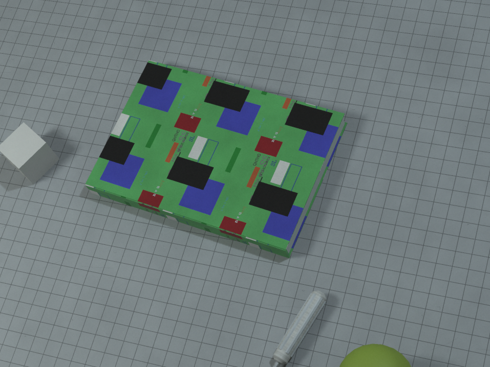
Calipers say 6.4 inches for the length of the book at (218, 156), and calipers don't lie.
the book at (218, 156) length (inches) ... 6.4
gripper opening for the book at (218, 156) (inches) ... 4.5
